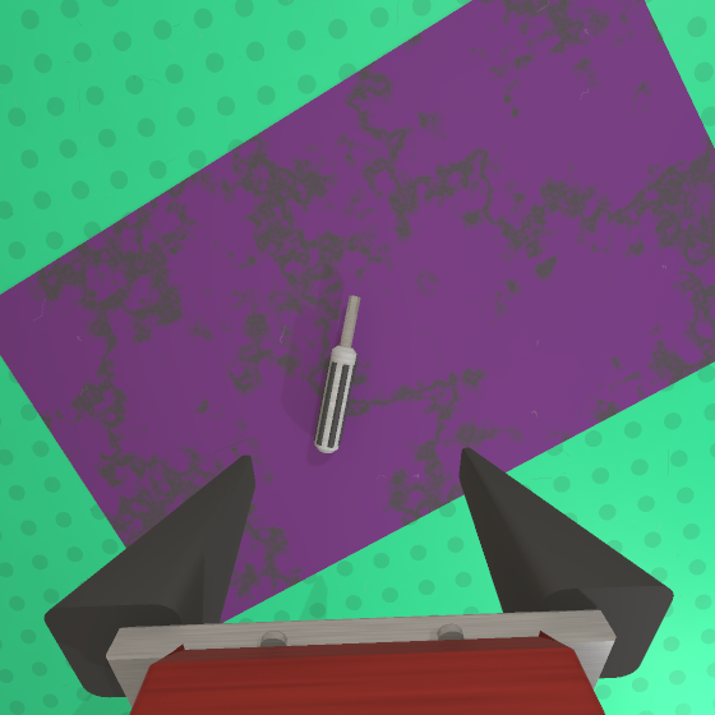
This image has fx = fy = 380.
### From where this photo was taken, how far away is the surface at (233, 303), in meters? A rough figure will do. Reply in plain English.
The range from the camera to the surface at (233, 303) is 0.24 metres.

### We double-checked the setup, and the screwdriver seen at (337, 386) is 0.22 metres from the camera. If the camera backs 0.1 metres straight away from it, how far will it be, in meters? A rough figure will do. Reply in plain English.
Going by the figure you gave, it's 0.32 metres.

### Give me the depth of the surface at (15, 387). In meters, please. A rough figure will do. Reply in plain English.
The distance between the lens and the surface at (15, 387) is 0.24 metres.

